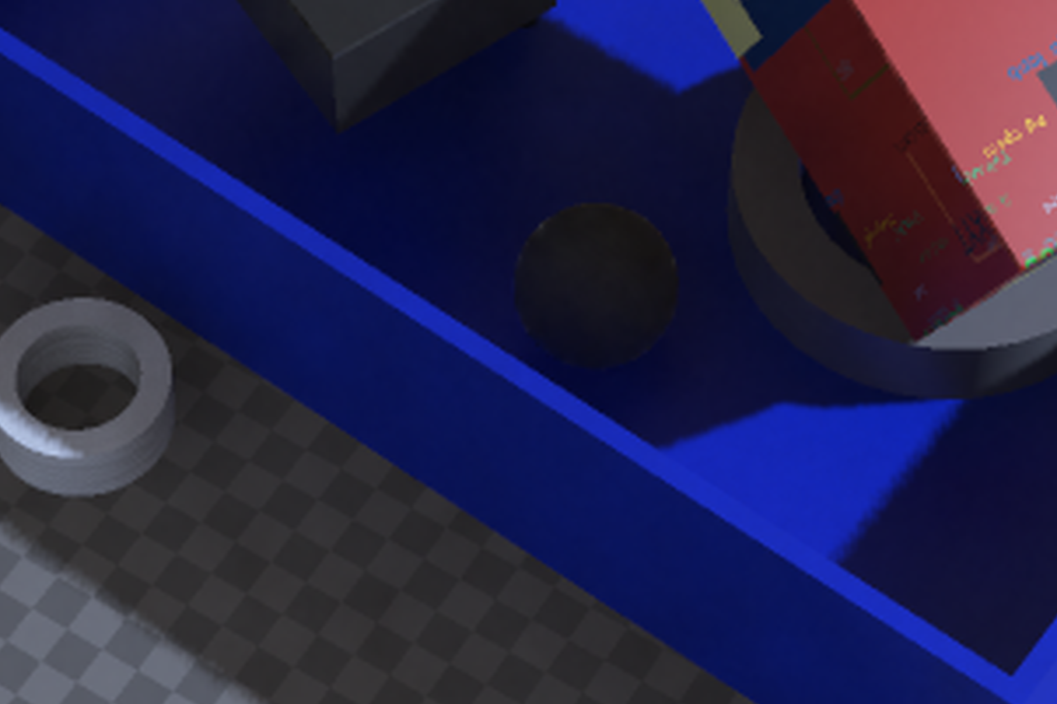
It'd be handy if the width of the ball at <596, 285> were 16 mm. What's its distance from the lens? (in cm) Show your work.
Actual size ≈ 4.1 cm
Edges: (516, 285), (677, 285)
Size in the image = 677 - 516 = 161 px
Focal length ≈ 4130 px
Depth = focal length * actual size / size in the image = 4130 * 4.1 / 161 = 105.2 cm
